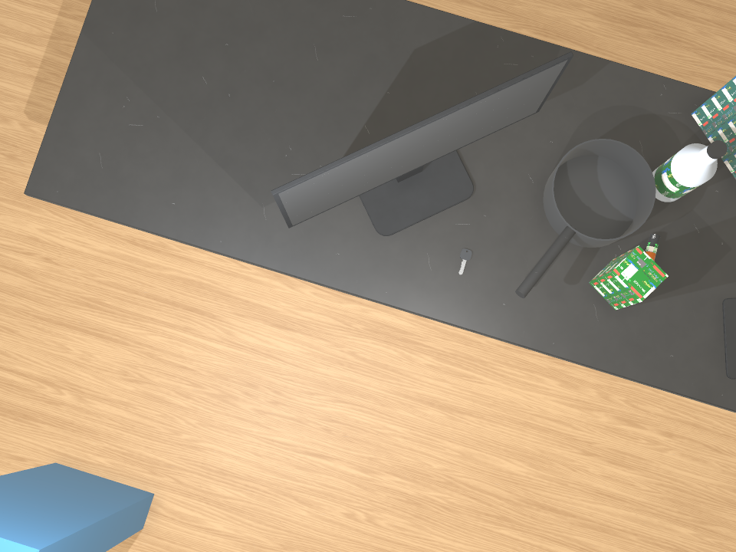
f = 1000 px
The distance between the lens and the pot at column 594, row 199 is 204 cm.
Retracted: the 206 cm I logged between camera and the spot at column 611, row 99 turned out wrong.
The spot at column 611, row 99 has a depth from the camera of 207 cm.
